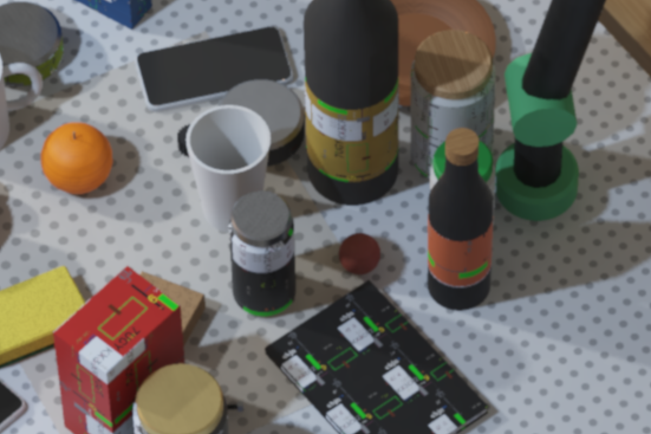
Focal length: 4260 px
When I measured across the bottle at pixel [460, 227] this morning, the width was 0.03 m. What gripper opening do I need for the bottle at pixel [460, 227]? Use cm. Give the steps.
True span ≈ 3.0 cm (as stated)
Answer: 3.0 cm
